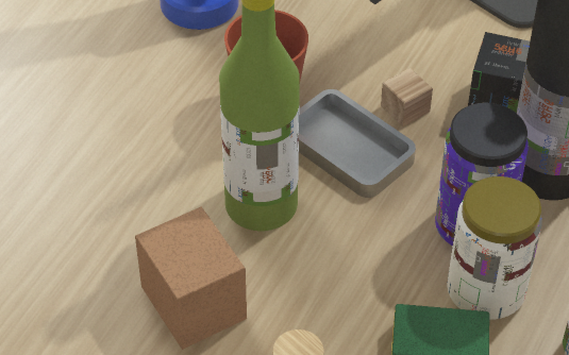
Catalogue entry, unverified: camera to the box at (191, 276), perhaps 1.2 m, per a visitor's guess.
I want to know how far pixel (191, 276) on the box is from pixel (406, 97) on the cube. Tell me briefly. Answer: I get 0.35 m.
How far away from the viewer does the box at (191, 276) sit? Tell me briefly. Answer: 1.32 m from the camera.
